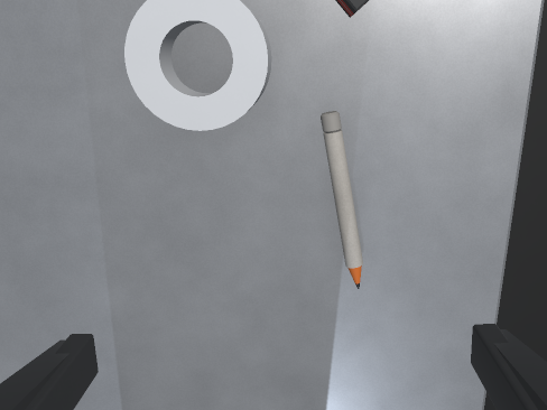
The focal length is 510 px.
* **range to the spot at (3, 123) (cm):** 25.7
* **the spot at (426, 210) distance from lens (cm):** 25.2
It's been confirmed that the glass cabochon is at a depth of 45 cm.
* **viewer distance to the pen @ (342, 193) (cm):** 24.4
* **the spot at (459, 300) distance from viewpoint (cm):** 26.5
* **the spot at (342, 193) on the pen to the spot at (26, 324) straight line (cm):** 18.6
